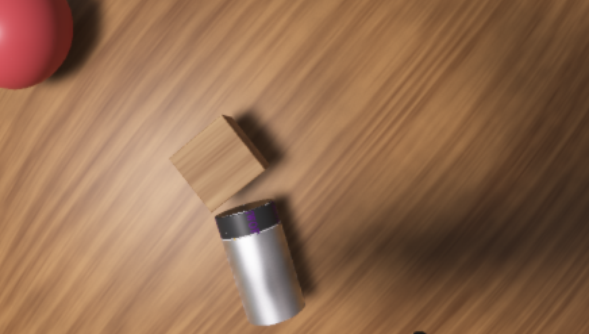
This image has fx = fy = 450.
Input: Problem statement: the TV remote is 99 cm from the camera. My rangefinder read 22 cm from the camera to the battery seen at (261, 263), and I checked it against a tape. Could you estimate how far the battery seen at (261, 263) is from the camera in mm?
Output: 220 millimeters.
